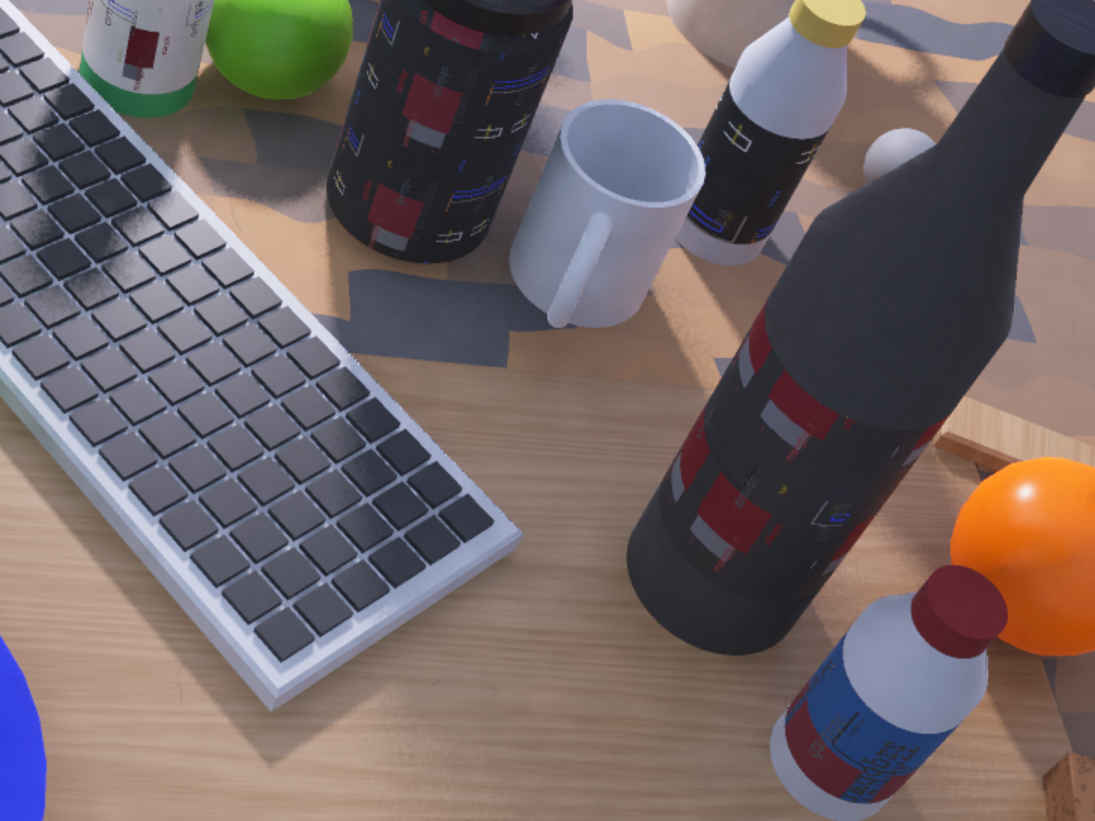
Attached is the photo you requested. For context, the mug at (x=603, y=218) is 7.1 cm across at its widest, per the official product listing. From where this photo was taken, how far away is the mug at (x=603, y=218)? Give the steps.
Physical size ≈ 7.1 cm (as stated)
Edge pixels: (537, 185), (668, 250)
Size in pixels = √((668 - 537)² + (250 - 185)²) = 146 px
Focal length ≈ 1870 px
Distance from the camera = focal length · physical size / size in pixels = 1870 · 7.1 / 146 = 90.9 cm
